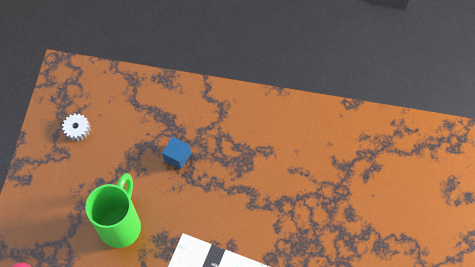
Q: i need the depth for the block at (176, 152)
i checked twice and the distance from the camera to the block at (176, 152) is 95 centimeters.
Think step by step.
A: Distance ≈ 95.0 cm, as given
There's nothing to calculate: the depth is 95.0 cm.
